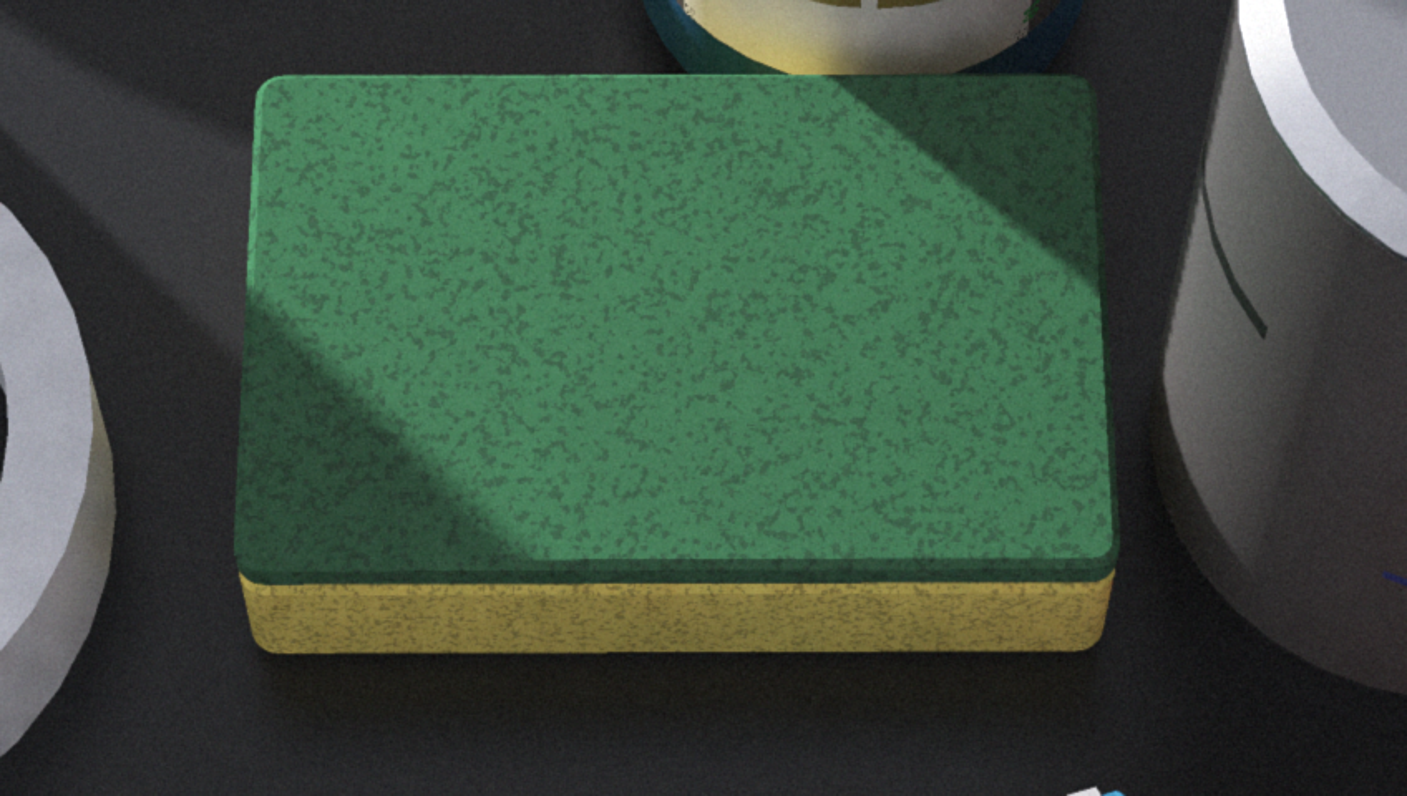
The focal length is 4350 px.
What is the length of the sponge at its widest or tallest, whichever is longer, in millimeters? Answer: about 106 mm
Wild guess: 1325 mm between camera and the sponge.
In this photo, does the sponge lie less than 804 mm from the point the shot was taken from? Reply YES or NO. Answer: YES
